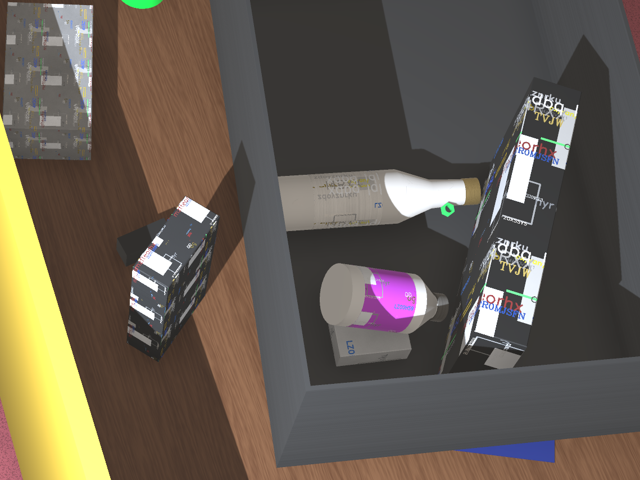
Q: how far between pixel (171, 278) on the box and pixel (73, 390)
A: 0.15 m
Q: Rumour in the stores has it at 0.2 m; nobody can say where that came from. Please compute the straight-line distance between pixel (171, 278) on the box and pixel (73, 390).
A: 0.15 m
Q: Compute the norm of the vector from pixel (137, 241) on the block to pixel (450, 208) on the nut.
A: 0.35 m
